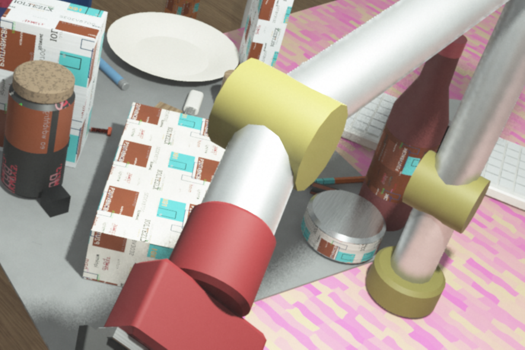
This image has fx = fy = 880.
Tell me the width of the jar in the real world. Approx. 61 millimeters.
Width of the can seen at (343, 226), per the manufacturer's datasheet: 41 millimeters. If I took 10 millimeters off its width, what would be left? 31 millimeters.
